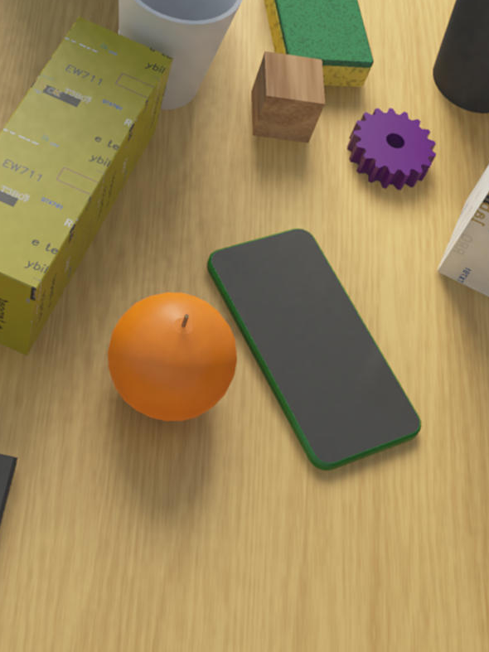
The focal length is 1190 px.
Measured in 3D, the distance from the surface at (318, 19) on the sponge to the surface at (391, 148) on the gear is 115mm.
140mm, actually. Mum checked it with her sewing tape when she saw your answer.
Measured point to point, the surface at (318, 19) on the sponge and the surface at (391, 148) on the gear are 140mm apart.
